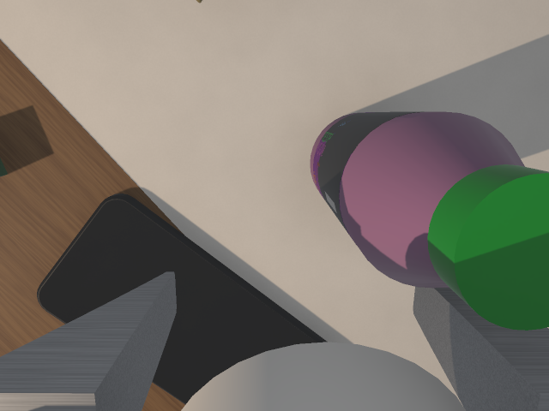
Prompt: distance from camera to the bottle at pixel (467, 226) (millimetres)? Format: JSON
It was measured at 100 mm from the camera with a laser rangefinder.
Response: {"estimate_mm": 100}

